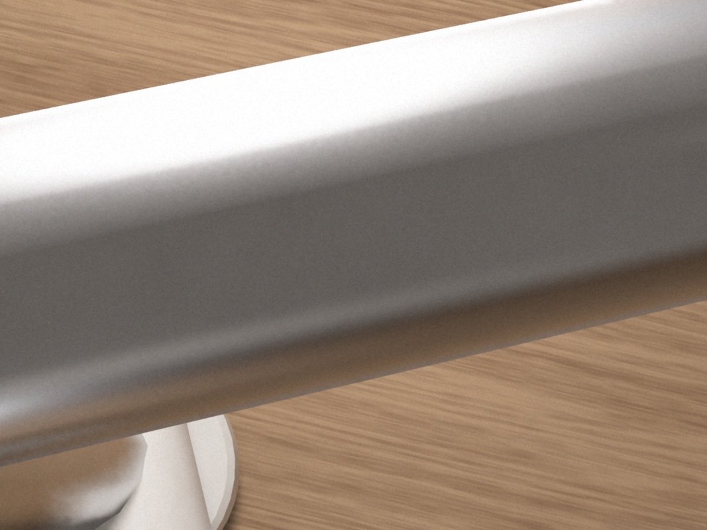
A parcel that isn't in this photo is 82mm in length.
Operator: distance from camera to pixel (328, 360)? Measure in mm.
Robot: 303
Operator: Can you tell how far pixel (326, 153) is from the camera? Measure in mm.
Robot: 292
